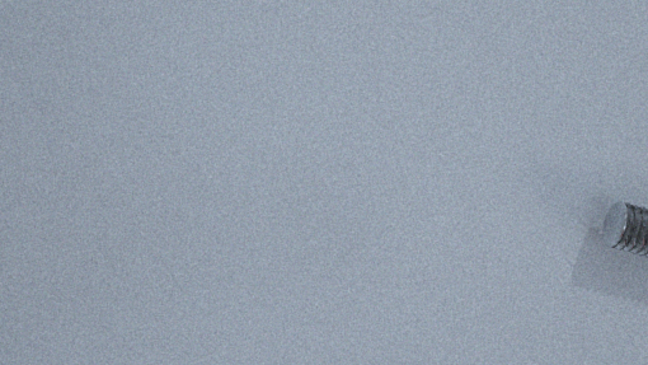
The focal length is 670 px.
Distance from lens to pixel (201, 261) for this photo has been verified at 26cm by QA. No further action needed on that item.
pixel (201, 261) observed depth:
26cm.
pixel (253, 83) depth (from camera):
26.5cm.
